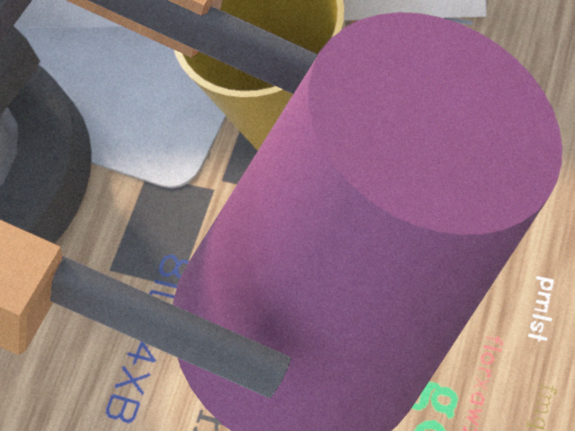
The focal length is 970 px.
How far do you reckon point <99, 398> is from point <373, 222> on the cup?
It's about 0.362 m.

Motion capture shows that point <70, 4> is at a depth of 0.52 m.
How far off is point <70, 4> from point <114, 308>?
It comes to 0.381 m.

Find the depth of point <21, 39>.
0.422 m from the camera.

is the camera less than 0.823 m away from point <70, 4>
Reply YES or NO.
YES

